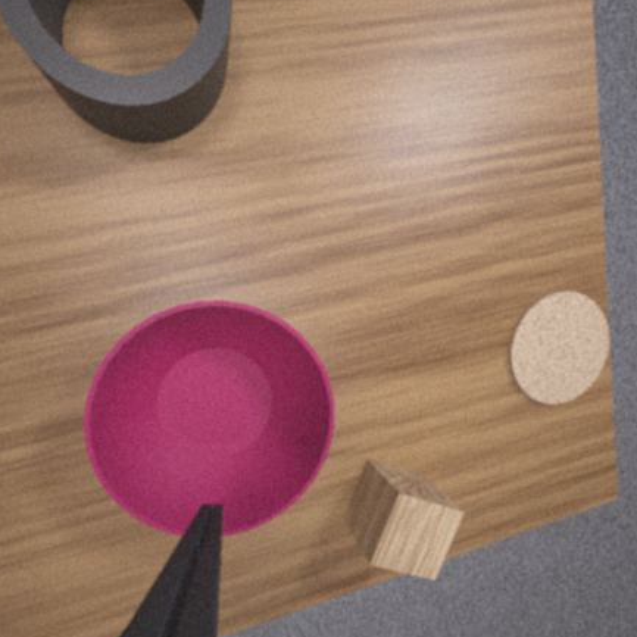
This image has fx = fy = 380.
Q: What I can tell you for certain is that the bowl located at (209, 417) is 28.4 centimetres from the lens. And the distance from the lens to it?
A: 28.4 centimetres.
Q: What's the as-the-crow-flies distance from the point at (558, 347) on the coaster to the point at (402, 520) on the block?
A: 21.7 centimetres.
